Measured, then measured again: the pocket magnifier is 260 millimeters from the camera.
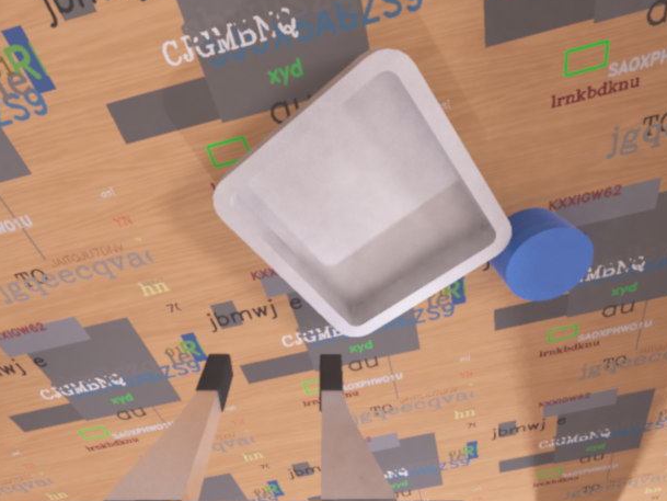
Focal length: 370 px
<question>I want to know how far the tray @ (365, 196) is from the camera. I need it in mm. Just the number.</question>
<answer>200</answer>
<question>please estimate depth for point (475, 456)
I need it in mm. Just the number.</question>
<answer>330</answer>
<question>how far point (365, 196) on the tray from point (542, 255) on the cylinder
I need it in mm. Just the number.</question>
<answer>99</answer>
